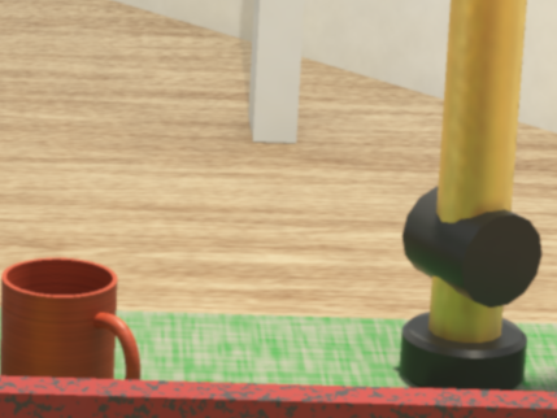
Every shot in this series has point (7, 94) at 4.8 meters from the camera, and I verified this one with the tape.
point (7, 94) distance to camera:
4.8 meters
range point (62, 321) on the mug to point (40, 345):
0.02 meters
